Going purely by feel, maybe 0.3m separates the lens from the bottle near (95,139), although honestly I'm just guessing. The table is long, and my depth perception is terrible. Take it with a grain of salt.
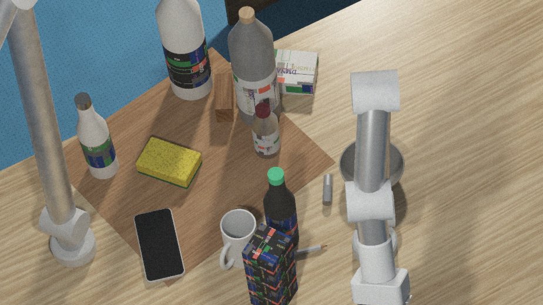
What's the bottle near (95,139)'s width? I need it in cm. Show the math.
Distance ≈ 258.2 cm
Edge pixels: (79, 140), (108, 130)
Apparent size = √((108 - 79)² + (140 - 130)²) = 31 px
Focal length ≈ 1340 px
Physical size = distance × apparent size / focal length = 258.2 × 31 / 1340 = 6.0 cm
